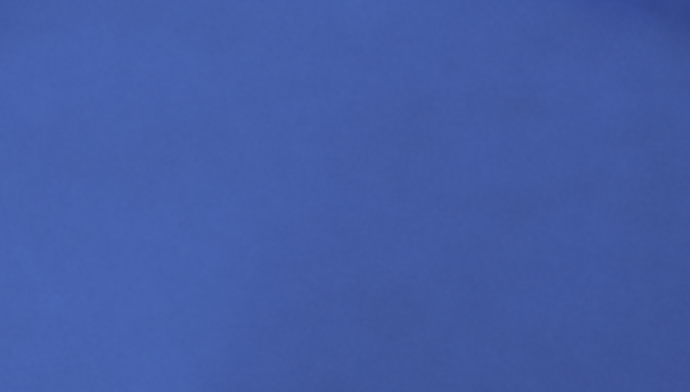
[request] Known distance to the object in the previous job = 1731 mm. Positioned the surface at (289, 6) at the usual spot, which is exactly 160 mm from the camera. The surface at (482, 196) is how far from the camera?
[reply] 134 mm.
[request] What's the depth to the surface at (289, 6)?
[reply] 160 mm.
